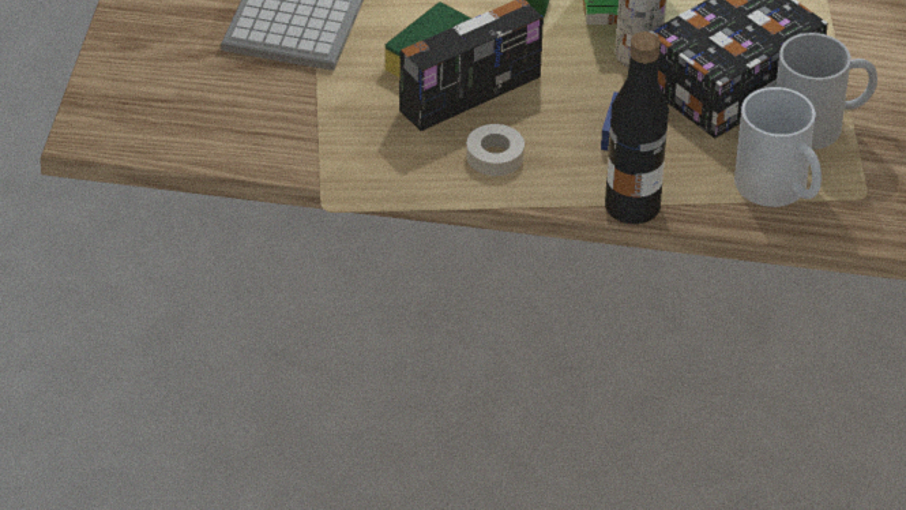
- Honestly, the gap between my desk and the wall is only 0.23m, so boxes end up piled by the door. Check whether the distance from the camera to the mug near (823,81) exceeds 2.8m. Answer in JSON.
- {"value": true}
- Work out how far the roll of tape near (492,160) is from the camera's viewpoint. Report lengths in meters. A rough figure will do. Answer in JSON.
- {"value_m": 3.6}
